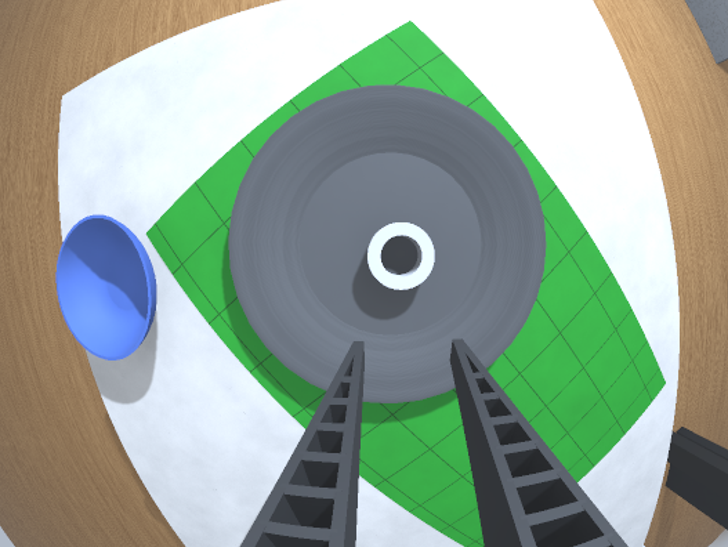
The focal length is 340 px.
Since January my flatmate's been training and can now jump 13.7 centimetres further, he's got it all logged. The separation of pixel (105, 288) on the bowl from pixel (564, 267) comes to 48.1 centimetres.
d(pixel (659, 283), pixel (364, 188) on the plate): 38.1 centimetres
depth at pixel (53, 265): 110.8 centimetres
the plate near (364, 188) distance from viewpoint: 28.4 centimetres
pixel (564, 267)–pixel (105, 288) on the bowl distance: 48.1 centimetres
